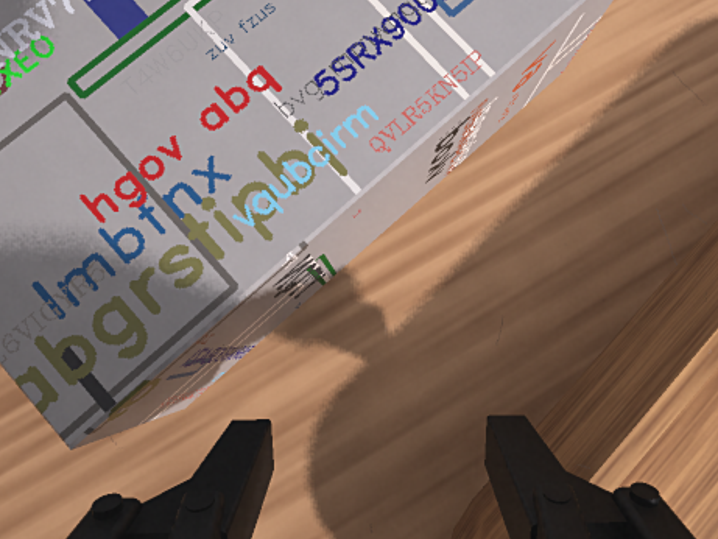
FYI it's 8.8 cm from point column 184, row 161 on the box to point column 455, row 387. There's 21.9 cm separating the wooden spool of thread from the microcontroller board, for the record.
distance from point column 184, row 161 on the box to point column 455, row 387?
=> 8.8 cm
